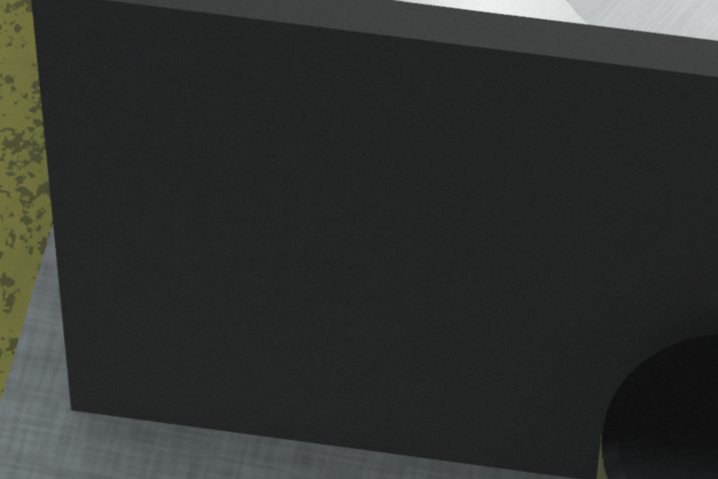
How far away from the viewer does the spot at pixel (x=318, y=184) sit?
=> Around 1.192 m
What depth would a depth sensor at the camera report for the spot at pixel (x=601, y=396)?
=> Around 1.265 m
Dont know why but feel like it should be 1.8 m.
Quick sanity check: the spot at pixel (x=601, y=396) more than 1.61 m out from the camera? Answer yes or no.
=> No
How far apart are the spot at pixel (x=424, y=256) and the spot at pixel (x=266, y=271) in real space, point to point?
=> Around 0.05 m
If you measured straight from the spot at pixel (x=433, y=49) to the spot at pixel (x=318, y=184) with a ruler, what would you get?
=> Around 0.078 m
